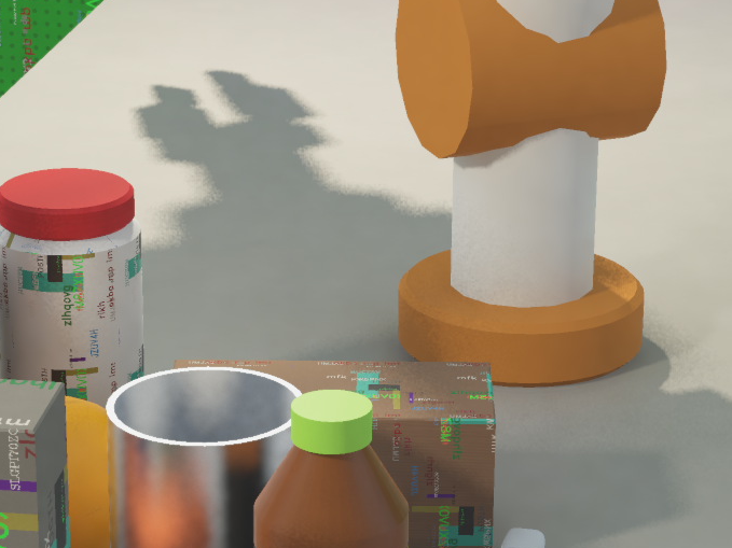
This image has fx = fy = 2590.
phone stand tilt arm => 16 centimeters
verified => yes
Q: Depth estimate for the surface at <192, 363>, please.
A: Approx. 116.3 centimeters
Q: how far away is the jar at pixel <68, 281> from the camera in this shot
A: Approx. 114.5 centimeters
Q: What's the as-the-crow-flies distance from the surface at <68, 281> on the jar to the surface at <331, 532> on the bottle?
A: Approx. 25 centimeters
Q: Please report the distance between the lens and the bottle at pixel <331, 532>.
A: Approx. 94.4 centimeters
